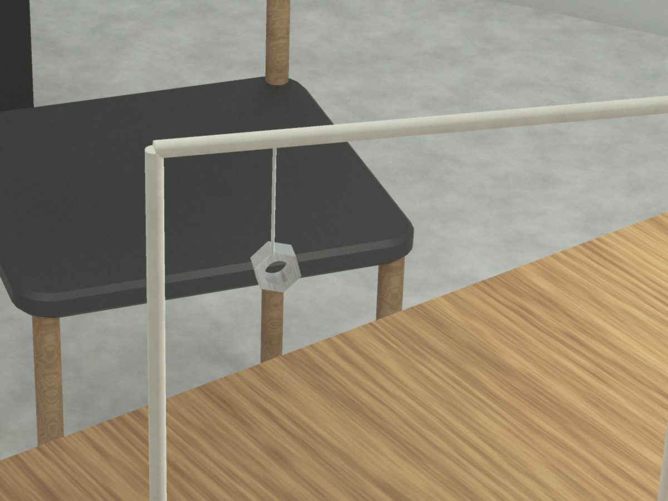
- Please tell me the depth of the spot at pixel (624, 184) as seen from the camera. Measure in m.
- 3.46 metres.
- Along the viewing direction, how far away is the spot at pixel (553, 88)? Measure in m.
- 3.74 metres.
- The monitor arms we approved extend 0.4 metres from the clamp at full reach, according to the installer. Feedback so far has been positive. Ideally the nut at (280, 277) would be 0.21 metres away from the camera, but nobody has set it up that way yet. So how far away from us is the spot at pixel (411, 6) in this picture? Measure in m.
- 4.01 metres.
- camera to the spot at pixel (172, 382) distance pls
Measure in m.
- 2.96 metres.
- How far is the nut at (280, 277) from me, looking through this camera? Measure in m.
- 1.35 metres.
